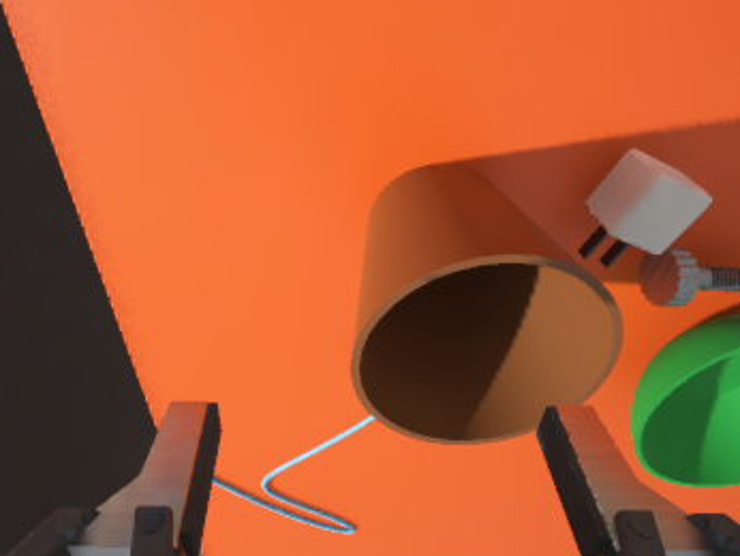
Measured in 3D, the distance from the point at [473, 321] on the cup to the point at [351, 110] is 11 centimeters.
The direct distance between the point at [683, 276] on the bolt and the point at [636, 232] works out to 4 centimeters.
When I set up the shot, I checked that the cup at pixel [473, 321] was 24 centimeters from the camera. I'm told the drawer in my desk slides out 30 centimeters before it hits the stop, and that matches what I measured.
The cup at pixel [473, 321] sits 24 centimeters from the camera.
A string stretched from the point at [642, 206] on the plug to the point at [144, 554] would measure 21 centimeters.
